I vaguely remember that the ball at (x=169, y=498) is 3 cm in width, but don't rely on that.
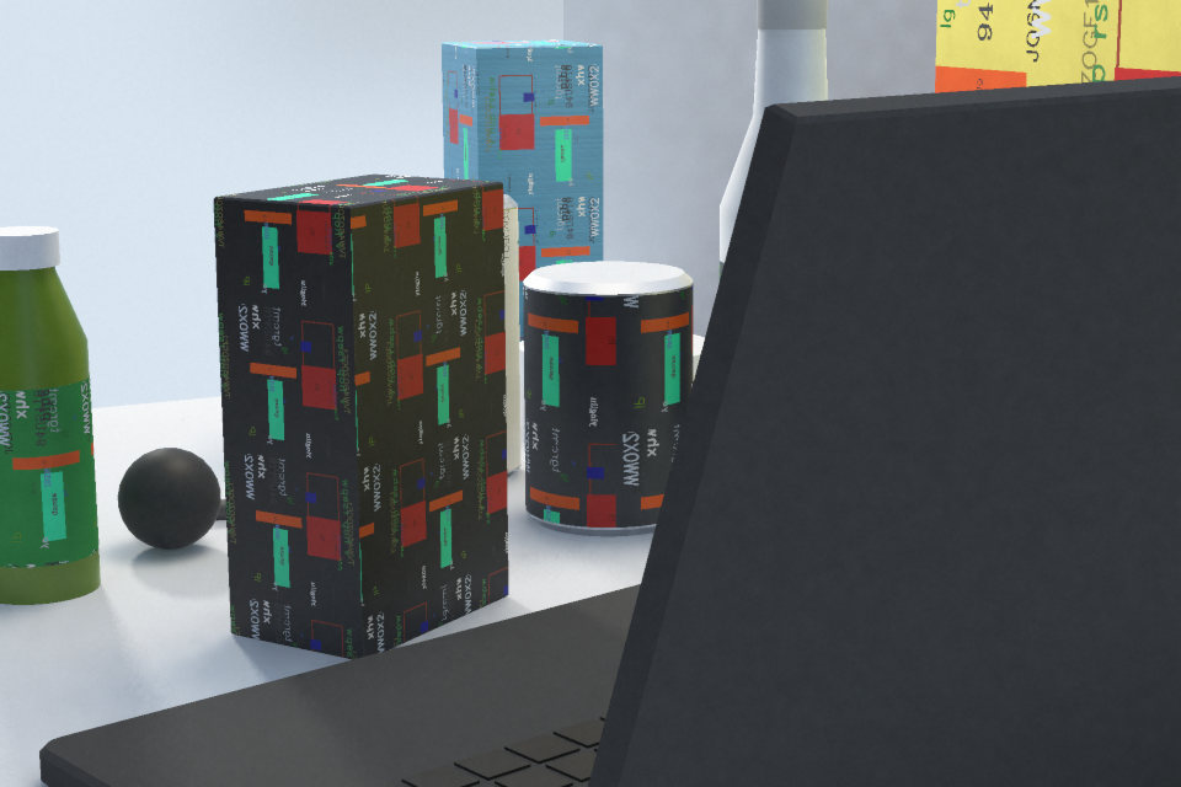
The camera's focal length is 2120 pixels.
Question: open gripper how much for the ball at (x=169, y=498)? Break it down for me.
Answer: Depth ≈ 88.0 cm
Edges: (133, 462), (205, 533)
Size in the image = sqrt((205 - 133)^2 + (533 - 462)^2) = 101 px
Physical size = depth * size in the image / focal length = 88.0 * 101 / 2120 = 4.2 cm
